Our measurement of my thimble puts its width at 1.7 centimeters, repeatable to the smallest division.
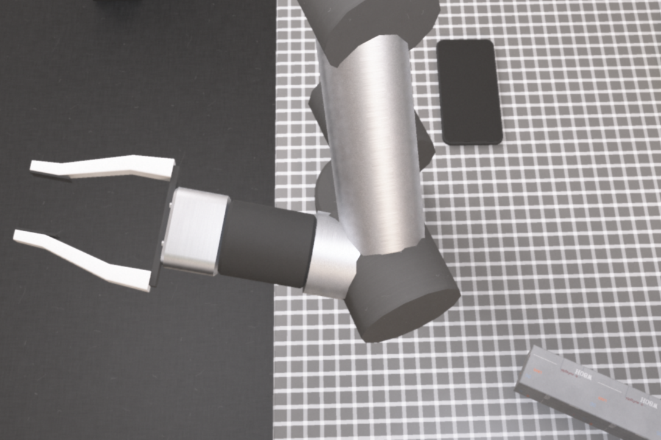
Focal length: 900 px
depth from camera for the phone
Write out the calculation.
Actual span: about 7.6 cm
Opposite edges: (439, 94), (498, 90)
Apparent span = sqrt((498 - 439)^2 + (94 - 90)^2) = 59 px
Depth = focal length * actual span / apparent span = 900 * 7.6 / 59 = 115.9 cm
